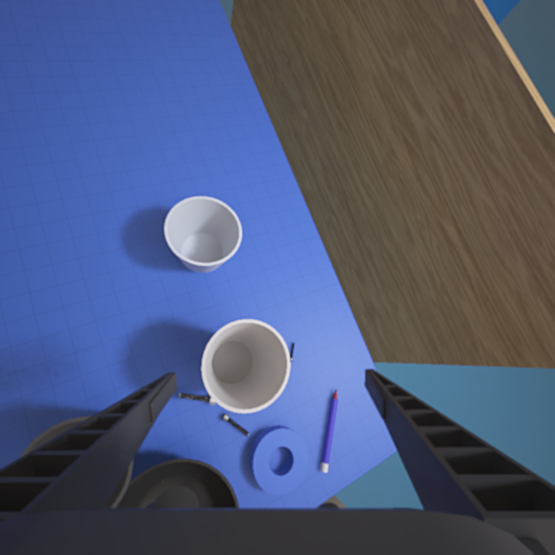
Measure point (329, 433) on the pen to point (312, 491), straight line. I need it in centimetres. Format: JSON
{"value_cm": 7.2}
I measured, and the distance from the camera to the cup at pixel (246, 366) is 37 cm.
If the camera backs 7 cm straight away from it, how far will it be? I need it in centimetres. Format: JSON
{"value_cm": 44}
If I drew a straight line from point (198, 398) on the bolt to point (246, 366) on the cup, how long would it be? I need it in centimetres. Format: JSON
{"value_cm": 7}
